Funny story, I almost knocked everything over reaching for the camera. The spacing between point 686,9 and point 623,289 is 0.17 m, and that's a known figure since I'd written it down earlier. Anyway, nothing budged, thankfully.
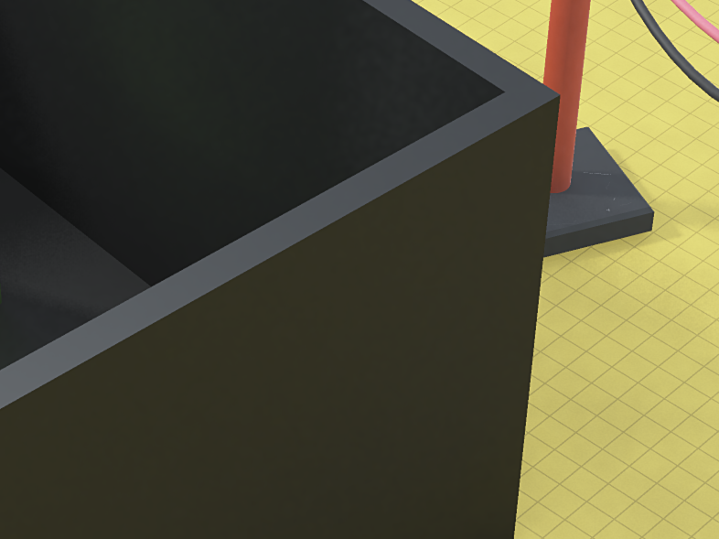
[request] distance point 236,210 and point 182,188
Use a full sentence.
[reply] As the crow flies, point 236,210 to point 182,188 is 0.035 m.
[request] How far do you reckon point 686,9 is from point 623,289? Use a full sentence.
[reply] Taking depth into account, point 686,9 and point 623,289 are 0.17 m apart.
